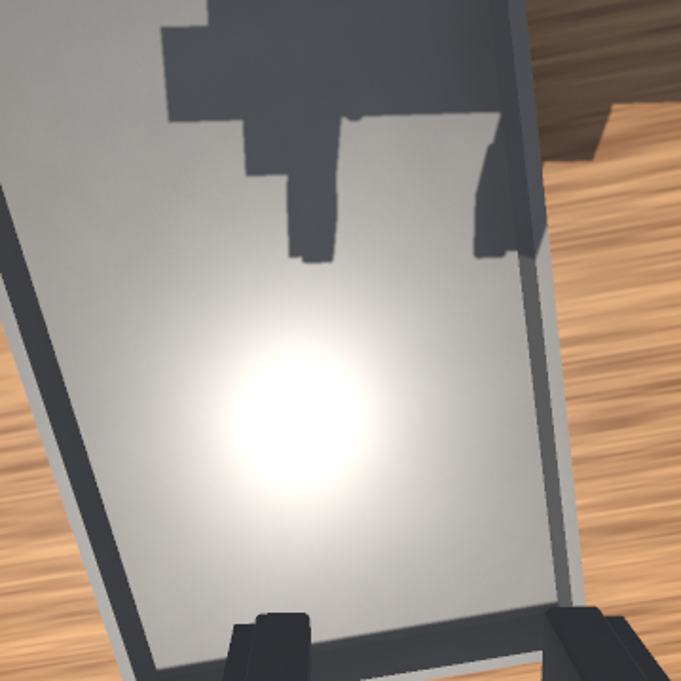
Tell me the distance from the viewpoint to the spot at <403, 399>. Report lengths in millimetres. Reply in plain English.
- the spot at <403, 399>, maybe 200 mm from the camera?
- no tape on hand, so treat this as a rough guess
237 mm from the camera.
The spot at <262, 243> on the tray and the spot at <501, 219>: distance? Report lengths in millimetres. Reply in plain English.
The distance is about 76 mm.
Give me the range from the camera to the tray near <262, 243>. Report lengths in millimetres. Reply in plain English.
It's about 223 mm away.
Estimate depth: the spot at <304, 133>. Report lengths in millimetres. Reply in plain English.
216 mm from the camera.
